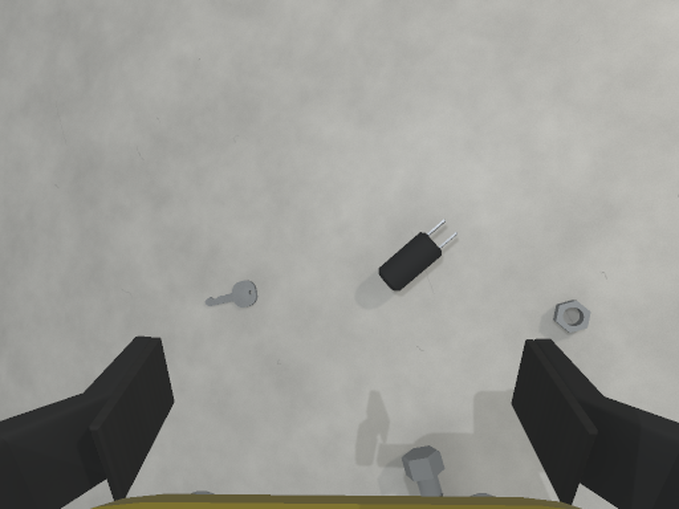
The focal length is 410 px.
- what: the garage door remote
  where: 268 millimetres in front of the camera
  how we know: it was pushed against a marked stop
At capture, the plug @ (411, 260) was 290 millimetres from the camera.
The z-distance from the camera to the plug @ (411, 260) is 290 millimetres.
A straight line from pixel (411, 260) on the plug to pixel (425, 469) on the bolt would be 144 millimetres long.
